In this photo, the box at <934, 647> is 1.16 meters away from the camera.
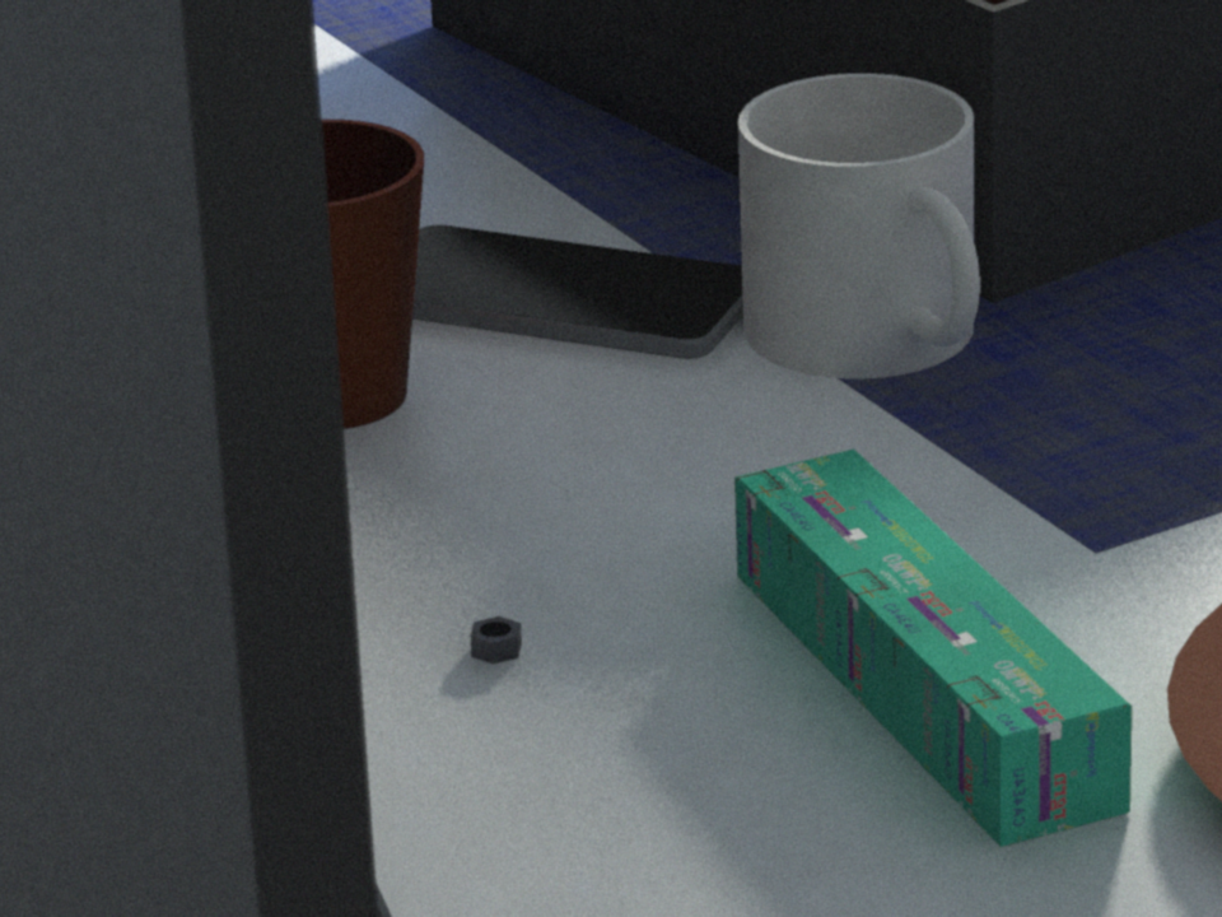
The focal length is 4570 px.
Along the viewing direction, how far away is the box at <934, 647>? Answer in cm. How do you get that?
Distance = 116.0 cm (from the question)
No estimate is needed, so the answer is 116.0 cm.
